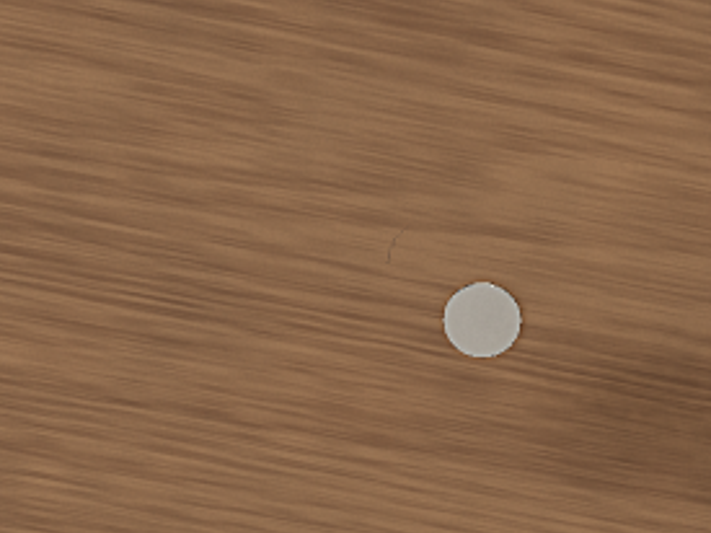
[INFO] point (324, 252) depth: 281mm
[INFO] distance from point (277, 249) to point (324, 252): 14mm
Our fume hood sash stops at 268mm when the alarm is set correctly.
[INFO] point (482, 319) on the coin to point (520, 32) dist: 85mm
